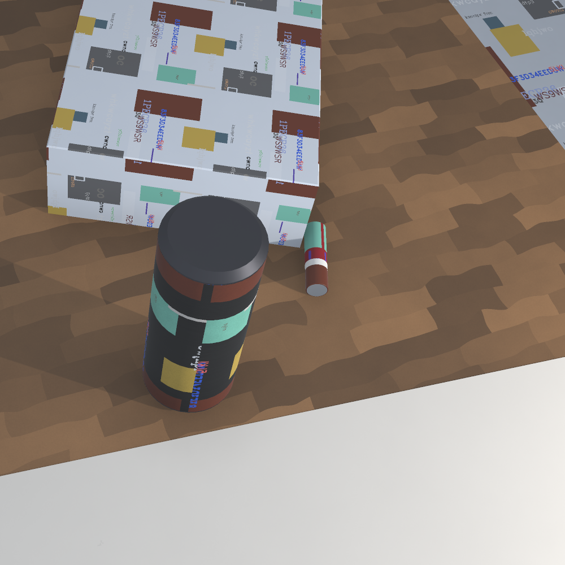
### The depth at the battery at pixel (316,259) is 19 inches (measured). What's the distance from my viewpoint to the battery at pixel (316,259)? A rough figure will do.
19 inches

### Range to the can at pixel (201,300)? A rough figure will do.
about 14 inches

